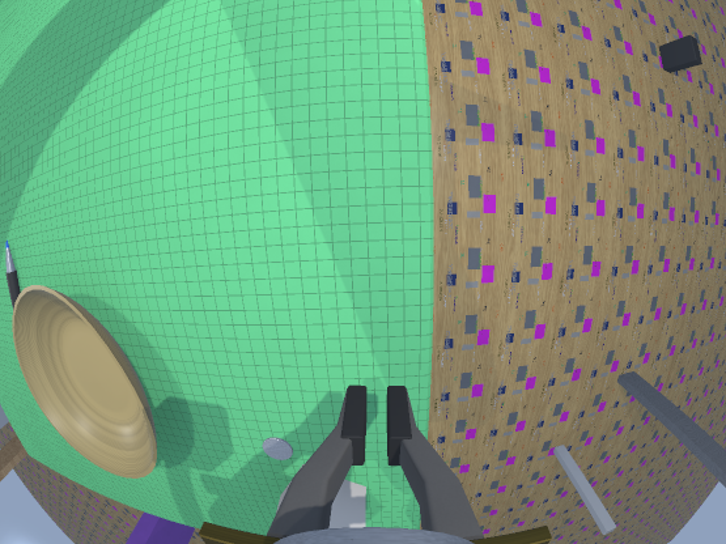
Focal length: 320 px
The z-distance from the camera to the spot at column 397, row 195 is 6 inches.
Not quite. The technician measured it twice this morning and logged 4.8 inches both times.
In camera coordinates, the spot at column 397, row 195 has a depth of 4.8 inches.
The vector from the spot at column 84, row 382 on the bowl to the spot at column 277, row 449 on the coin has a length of 5.6 inches.
